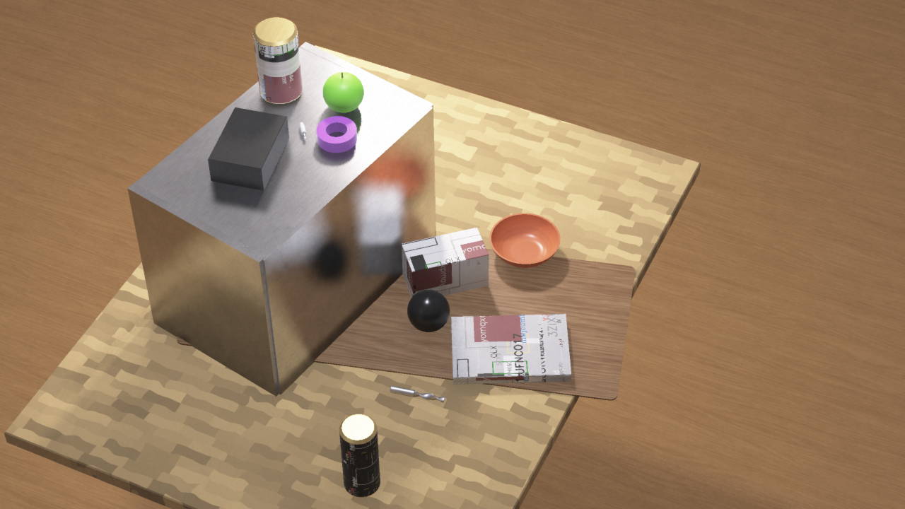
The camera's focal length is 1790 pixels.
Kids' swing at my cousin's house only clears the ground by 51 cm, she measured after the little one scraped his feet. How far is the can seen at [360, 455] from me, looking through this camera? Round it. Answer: Maybe 251 cm.
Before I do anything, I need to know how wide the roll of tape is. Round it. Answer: Roughly 6 cm.
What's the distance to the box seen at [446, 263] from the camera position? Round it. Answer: Its depth is about 280 cm.
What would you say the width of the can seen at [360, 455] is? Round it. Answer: 5 cm
